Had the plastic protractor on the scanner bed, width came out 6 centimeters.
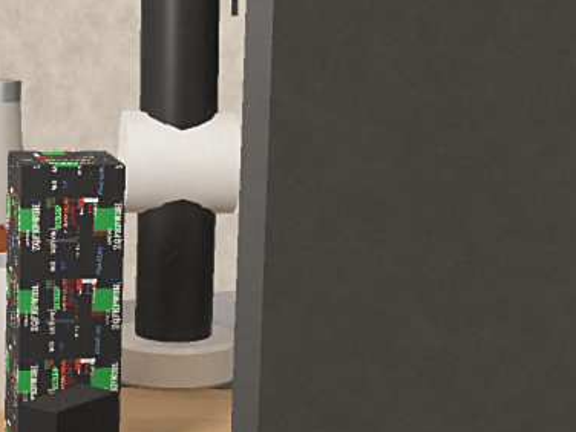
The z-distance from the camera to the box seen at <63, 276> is 116 centimeters.
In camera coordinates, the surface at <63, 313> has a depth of 117 centimeters.
